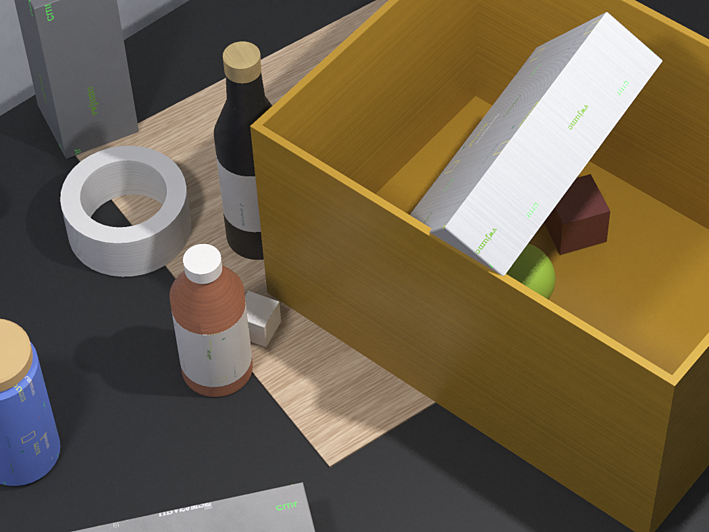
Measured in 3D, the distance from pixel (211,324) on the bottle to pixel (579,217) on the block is 0.35 meters.
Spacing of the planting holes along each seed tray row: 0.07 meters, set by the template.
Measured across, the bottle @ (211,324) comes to 0.06 meters.
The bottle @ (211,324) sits 1.63 meters from the camera.
